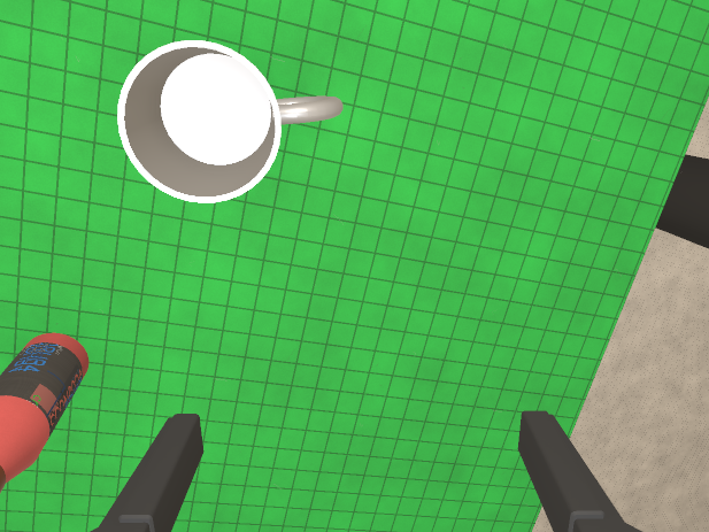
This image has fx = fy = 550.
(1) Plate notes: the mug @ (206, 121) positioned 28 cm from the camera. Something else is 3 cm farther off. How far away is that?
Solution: 31 cm.
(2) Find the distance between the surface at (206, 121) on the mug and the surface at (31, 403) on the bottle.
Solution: 15.7 cm.
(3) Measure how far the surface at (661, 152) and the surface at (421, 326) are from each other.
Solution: 18 cm.
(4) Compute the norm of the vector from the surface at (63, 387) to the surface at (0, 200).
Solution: 10.1 cm.
